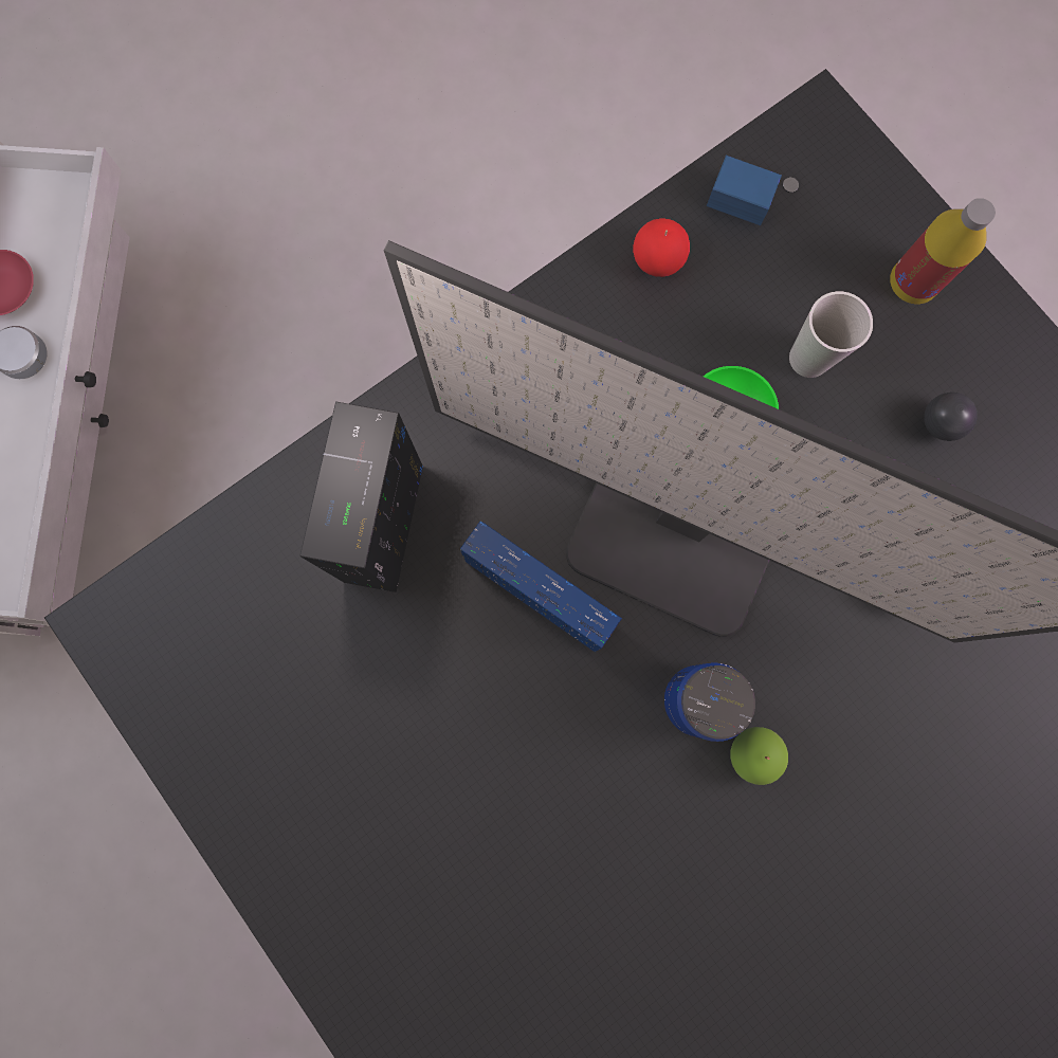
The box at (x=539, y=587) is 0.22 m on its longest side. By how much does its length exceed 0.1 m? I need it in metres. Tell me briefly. It works out to 0.12 m.
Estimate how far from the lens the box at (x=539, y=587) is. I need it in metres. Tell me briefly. The camera is 1.18 m from the box at (x=539, y=587).
